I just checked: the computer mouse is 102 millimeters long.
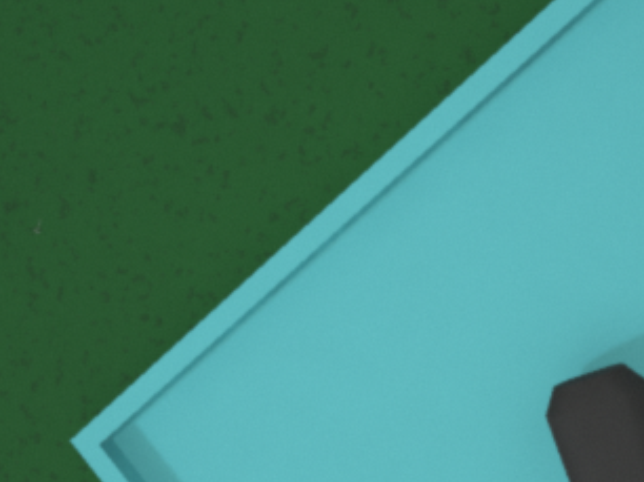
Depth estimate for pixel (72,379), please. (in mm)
284 millimeters

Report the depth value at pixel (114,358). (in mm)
279 millimeters

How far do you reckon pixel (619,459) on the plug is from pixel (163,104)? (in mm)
154 millimeters

